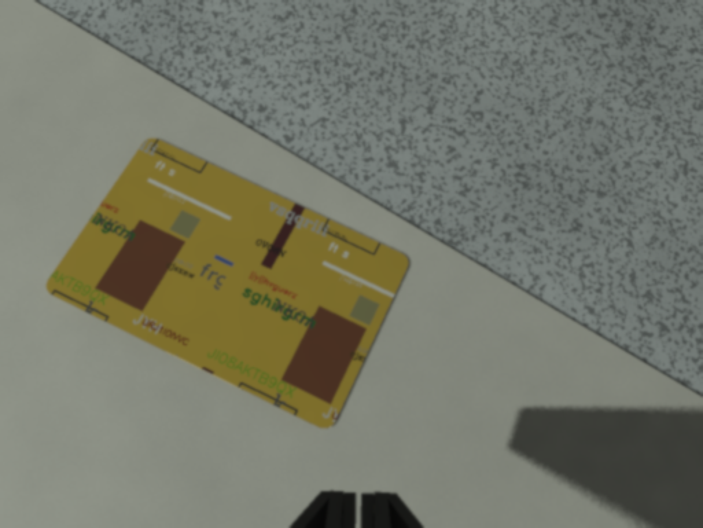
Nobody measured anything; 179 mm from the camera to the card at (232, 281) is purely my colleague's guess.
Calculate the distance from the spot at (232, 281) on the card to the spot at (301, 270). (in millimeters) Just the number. 19
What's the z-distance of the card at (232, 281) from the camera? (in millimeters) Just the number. 178
